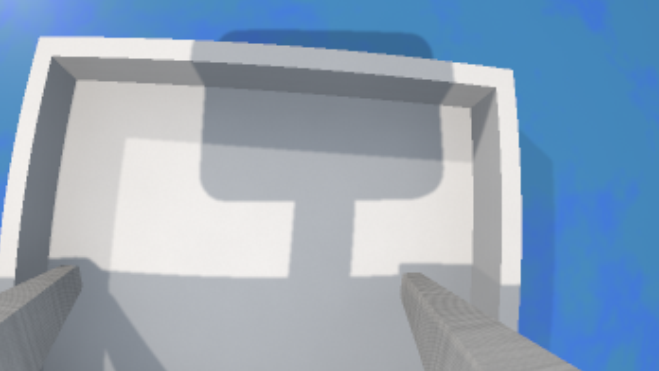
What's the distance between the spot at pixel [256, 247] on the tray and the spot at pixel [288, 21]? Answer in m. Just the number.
0.067

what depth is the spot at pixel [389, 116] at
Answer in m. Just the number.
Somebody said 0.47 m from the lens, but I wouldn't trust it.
0.126

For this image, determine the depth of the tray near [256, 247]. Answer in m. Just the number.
0.116

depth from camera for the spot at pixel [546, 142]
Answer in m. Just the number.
0.135

